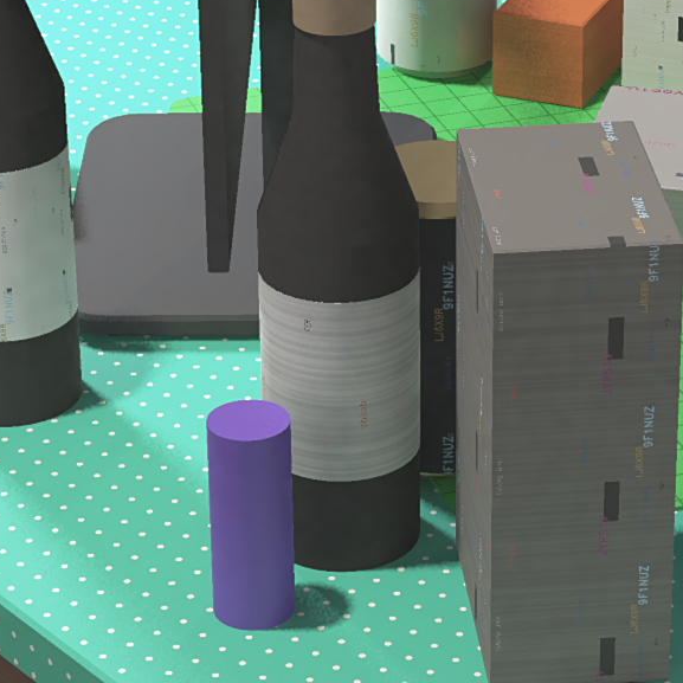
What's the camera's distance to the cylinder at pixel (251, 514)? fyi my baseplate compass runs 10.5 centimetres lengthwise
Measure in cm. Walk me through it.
Actual size ≈ 8.7 cm
Edges: (247, 399), (253, 630)
Apparent size = √((253 - 247)² + (630 - 399)²) = 231 px
Focal length ≈ 3190 px
Depth = focal length × actual size / apparent size = 3190 × 8.7 / 231 = 120.1 cm
